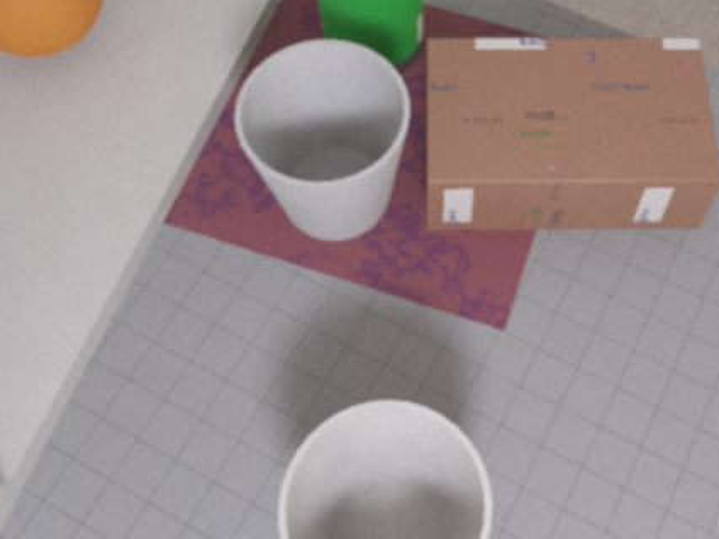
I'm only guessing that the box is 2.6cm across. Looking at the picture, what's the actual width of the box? I'd estimate 10.9cm.
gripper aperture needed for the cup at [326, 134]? Maybe 8.9cm.
